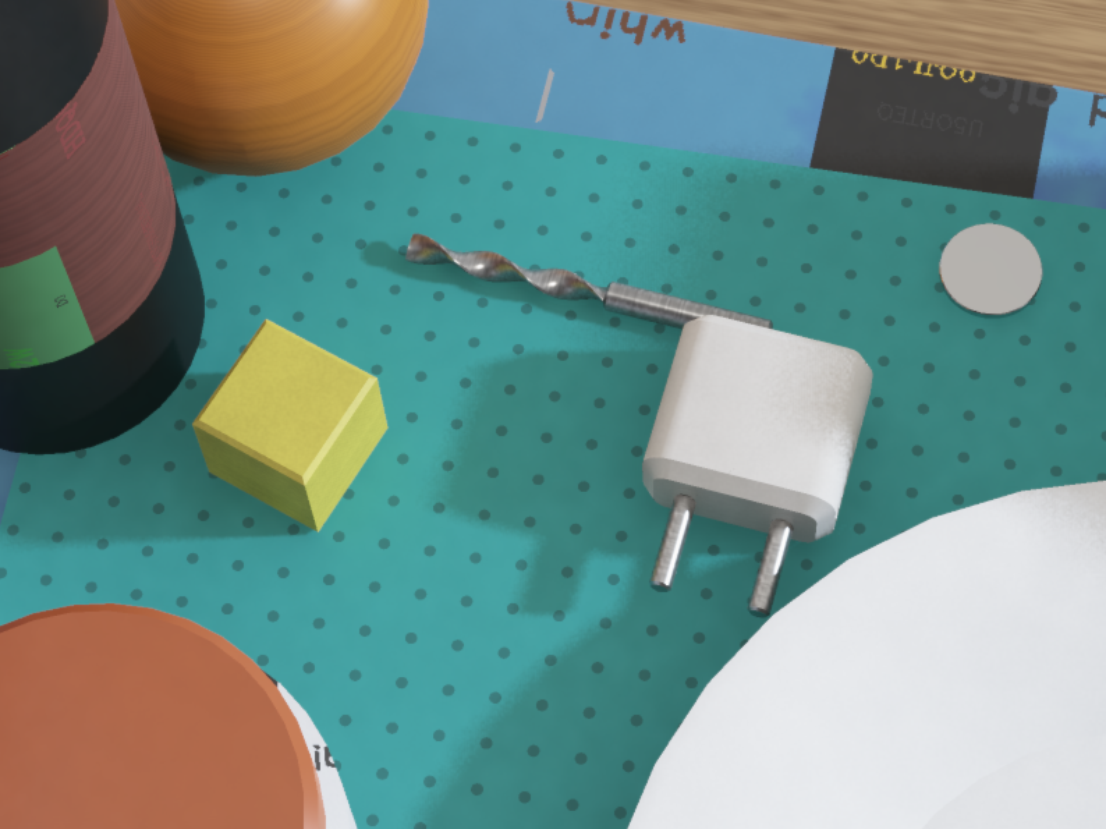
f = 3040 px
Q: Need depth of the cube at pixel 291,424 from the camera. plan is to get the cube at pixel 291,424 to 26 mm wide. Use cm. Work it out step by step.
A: Real span ≈ 3.2 cm
Edge pixels: (220, 384), (362, 463)
Apparent span = √((362 − 220)² + (463 − 384)²) = 162 px
Depth = focal length × real span ÷ apparent span = 3040 × 3.2 ÷ 162 = 60.0 cm
